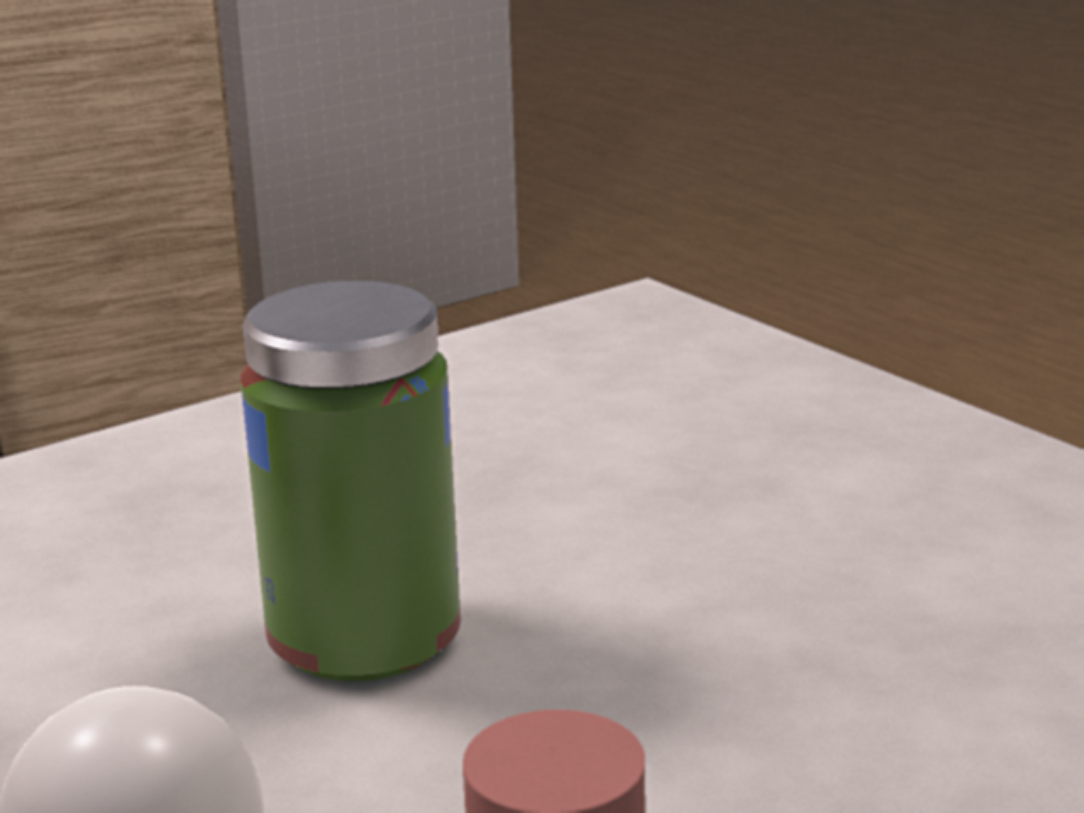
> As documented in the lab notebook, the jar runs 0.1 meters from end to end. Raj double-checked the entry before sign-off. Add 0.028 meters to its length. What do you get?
0.128 meters
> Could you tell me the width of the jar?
0.049 meters
